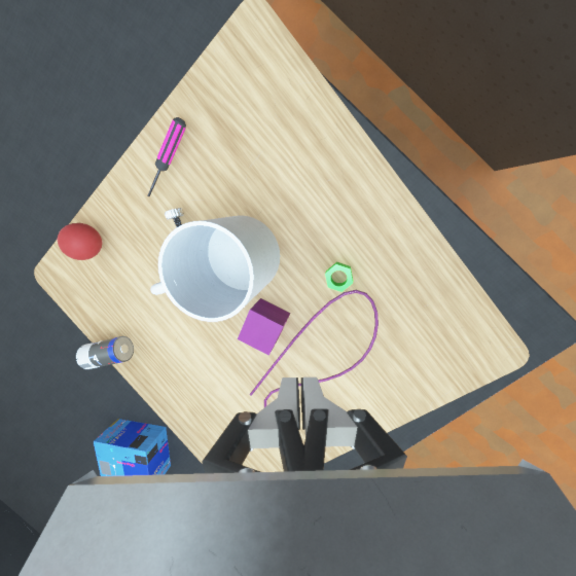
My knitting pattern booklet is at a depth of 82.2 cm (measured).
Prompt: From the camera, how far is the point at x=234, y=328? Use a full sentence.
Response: The camera sees the point at x=234, y=328 at a depth of 36.5 cm.

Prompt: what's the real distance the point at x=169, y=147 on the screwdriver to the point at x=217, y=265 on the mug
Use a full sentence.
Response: The 3D distance between the point at x=169, y=147 on the screwdriver and the point at x=217, y=265 on the mug comes to 12.9 cm.

